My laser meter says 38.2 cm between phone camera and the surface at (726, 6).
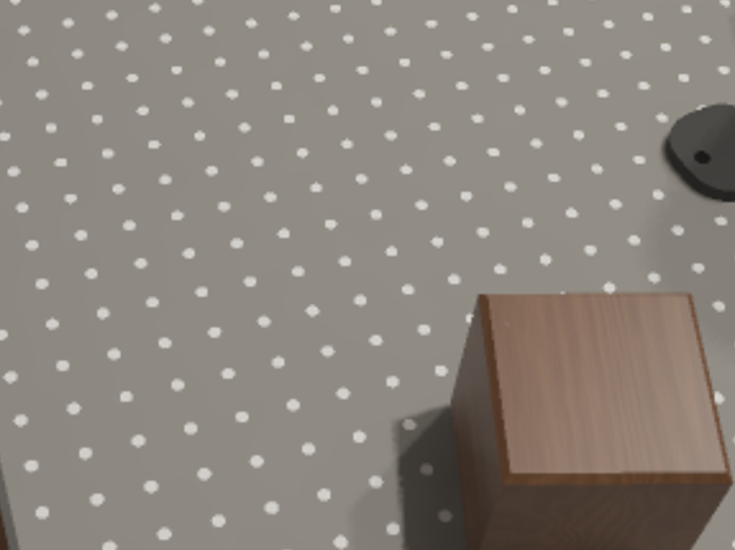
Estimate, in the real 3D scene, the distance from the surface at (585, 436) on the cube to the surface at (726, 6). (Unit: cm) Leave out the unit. 17.1
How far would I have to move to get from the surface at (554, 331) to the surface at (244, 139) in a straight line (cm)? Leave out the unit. 10.8
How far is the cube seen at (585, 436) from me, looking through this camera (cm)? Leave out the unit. 25.2
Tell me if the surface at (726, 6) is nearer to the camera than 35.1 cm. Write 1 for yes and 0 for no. 0
